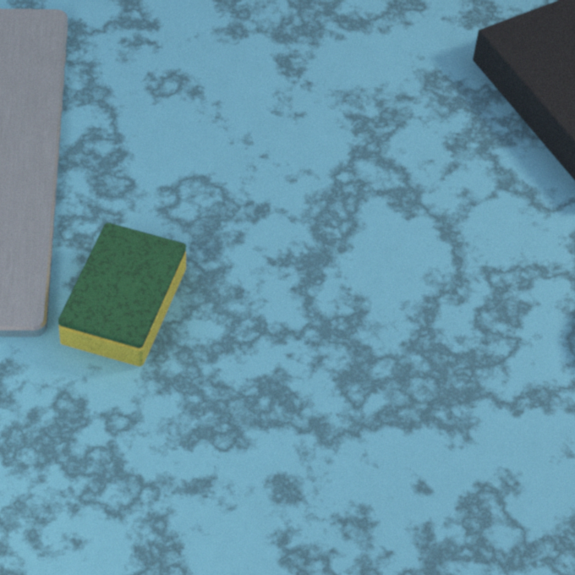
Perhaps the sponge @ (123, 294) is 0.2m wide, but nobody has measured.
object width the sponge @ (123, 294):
0.07m.
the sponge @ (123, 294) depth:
1.25m.
